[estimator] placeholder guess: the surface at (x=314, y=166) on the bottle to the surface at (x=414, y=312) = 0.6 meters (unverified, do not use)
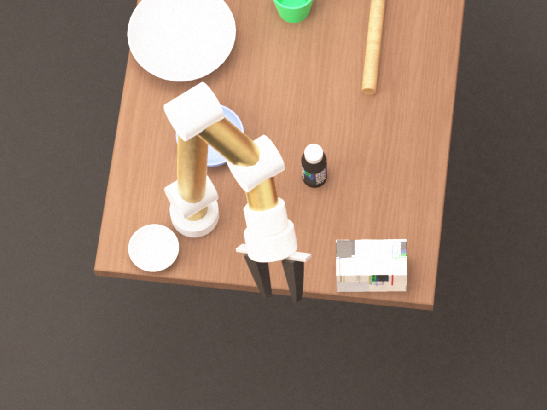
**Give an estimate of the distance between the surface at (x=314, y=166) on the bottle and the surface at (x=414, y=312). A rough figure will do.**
approx. 0.8 meters

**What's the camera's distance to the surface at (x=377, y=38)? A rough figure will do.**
approx. 4.2 meters

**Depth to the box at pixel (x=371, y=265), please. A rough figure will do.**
approx. 4 meters

